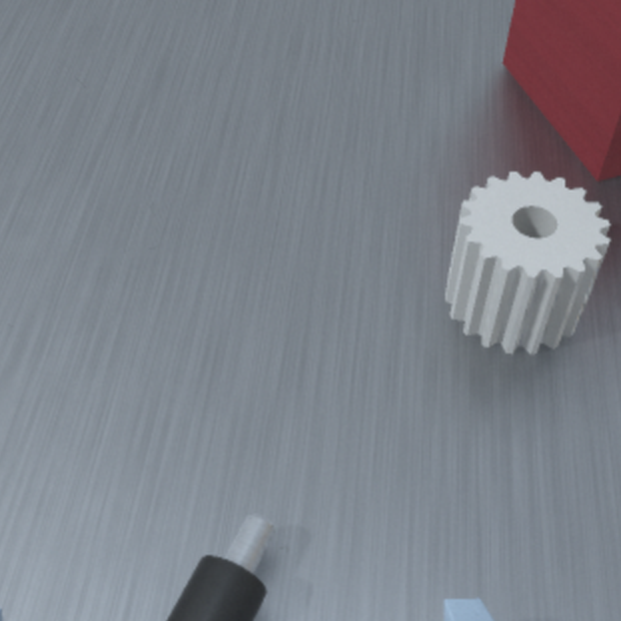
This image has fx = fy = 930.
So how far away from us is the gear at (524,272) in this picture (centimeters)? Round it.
approx. 17 cm
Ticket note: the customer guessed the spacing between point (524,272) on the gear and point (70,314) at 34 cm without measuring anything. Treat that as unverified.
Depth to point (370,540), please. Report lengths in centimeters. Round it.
approx. 16 cm
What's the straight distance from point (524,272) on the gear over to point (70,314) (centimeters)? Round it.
approx. 9 cm
